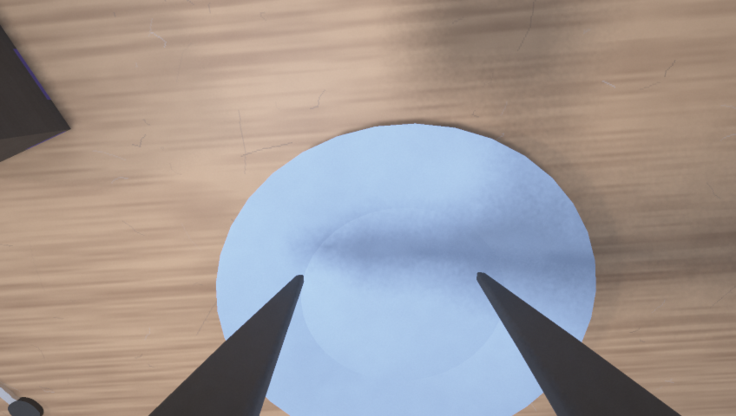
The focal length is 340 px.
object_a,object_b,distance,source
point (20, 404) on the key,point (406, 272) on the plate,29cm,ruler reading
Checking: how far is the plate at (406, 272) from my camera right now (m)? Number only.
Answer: 0.202
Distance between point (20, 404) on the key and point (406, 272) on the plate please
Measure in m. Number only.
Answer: 0.29
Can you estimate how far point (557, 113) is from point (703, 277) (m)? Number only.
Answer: 0.142
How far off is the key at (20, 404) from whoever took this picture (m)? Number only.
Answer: 0.242
